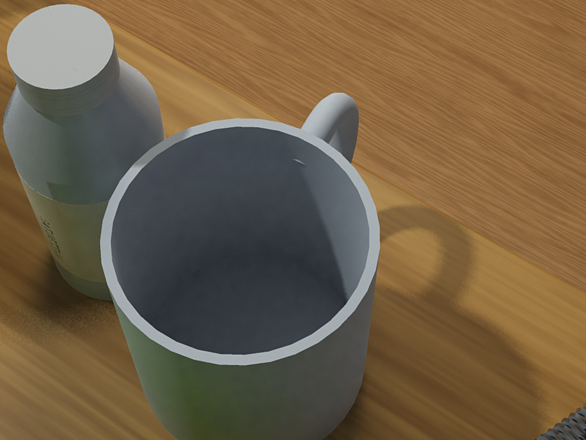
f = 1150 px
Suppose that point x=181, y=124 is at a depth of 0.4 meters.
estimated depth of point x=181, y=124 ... 0.4 meters
